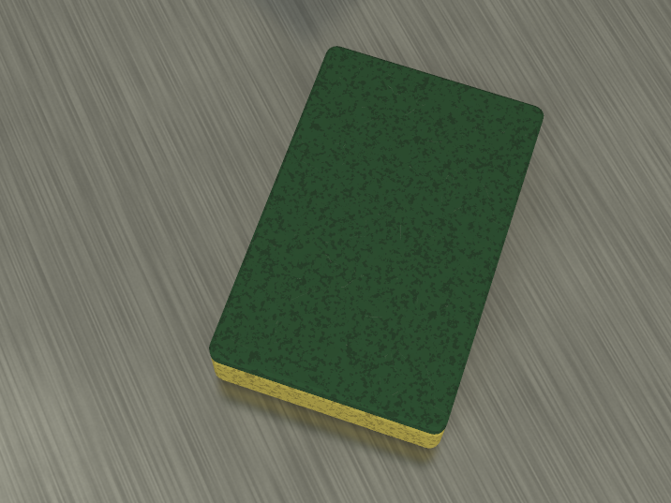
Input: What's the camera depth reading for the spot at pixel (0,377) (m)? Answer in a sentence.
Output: The distance between the lens and the spot at pixel (0,377) is 0.381 m.
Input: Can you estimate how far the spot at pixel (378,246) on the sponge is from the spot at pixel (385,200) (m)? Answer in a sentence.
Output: Going straight from the spot at pixel (378,246) on the sponge to the spot at pixel (385,200) covers 0.016 m.
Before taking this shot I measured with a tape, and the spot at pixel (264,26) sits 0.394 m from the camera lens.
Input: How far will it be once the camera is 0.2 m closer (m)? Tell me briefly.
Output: It works out to 0.194 m.
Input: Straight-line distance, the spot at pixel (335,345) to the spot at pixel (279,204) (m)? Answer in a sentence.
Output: A string stretched from the spot at pixel (335,345) to the spot at pixel (279,204) would measure 0.045 m.
